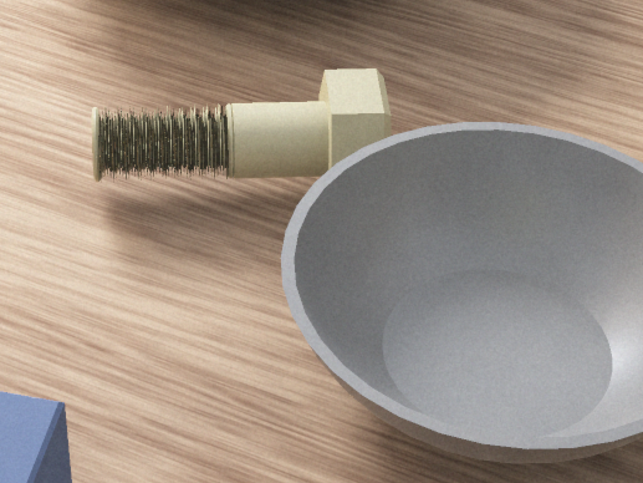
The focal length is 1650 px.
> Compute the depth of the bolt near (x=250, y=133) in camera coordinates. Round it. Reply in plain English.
It's 42 cm away.
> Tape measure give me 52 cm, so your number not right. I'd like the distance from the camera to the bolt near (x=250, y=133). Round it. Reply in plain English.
The depth is 52 cm.
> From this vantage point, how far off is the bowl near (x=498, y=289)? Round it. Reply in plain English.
Depth: 51 cm.
